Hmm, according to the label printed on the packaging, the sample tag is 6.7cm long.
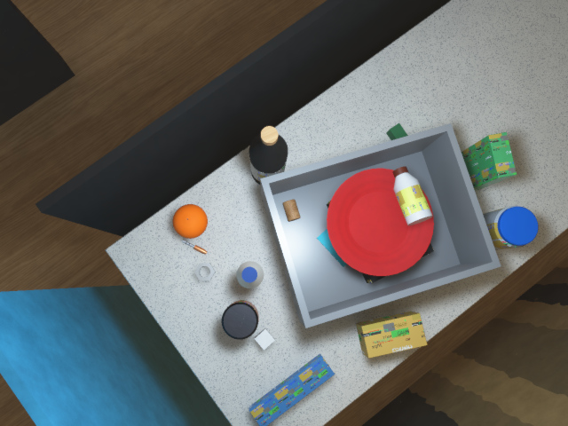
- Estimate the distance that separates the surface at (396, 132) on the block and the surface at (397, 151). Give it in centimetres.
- 9cm.
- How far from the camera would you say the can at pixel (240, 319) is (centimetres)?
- 104cm.
